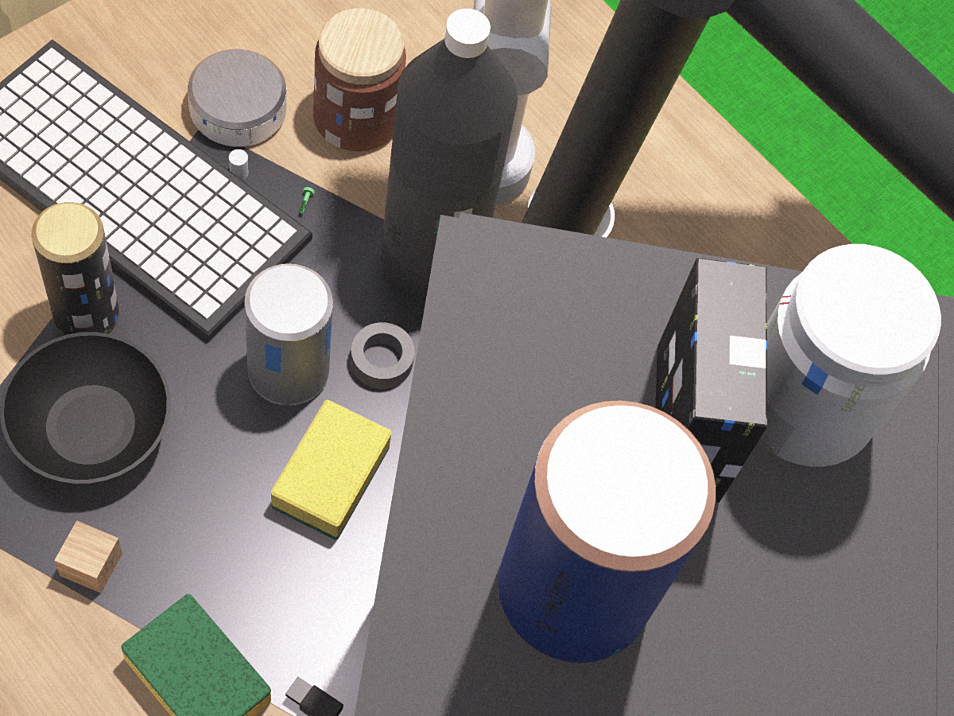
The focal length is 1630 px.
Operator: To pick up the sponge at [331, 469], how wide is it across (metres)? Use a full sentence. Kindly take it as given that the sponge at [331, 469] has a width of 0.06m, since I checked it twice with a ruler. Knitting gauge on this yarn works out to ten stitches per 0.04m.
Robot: Measured across, the sponge at [331, 469] comes to 0.06m.
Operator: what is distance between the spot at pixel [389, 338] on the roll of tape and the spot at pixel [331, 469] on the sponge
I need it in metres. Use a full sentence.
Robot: Measured in 3D, the distance from the spot at pixel [389, 338] on the roll of tape to the spot at pixel [331, 469] on the sponge is 0.13m.
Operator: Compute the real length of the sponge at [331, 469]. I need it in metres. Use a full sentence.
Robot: The span of the sponge at [331, 469] along its longest direction is 0.09m.
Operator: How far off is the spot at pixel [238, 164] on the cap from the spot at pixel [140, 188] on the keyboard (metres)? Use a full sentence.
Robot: Taking depth into account, the spot at pixel [140, 188] on the keyboard and the spot at pixel [238, 164] on the cap are 0.08m apart.
